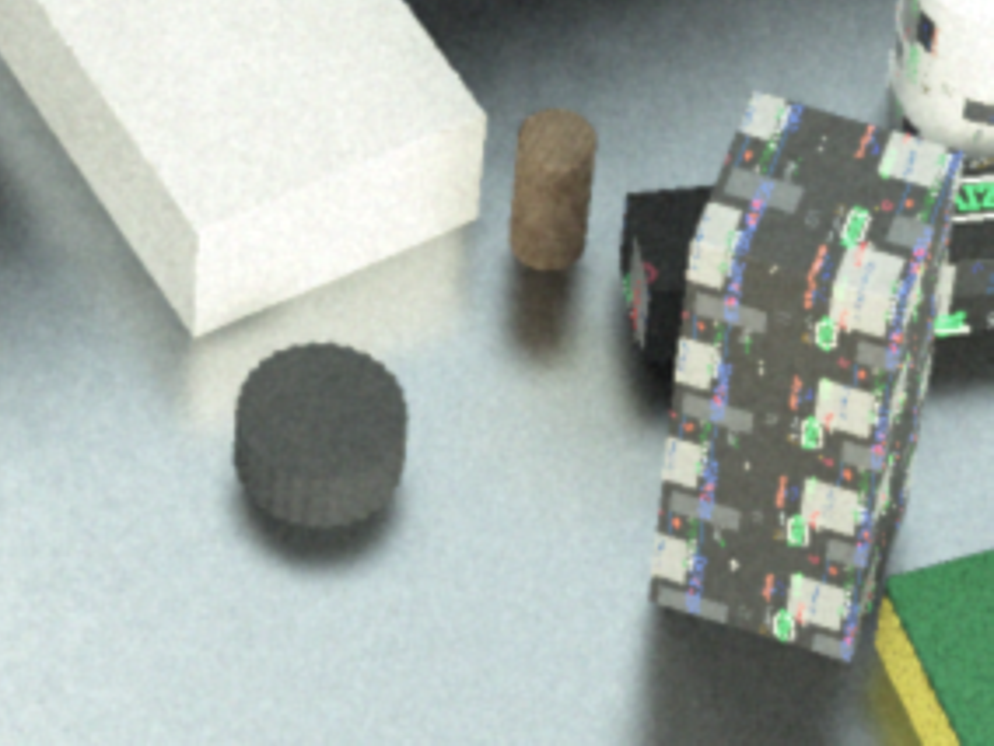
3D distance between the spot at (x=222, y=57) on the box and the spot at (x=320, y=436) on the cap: 0.15 m
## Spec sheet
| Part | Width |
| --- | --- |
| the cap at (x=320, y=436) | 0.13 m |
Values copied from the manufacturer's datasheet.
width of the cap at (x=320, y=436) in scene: 0.13 m
